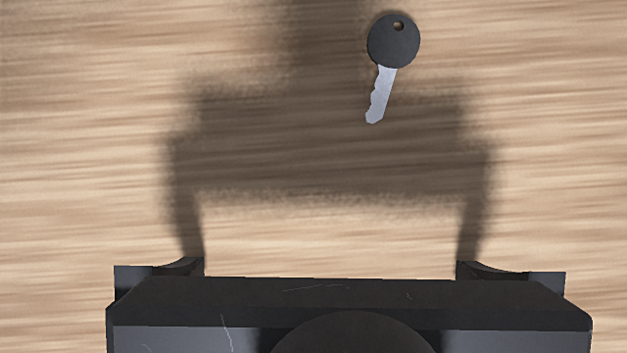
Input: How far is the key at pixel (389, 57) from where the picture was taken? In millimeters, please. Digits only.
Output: 156
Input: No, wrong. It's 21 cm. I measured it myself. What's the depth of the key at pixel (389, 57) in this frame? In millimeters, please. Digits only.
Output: 210
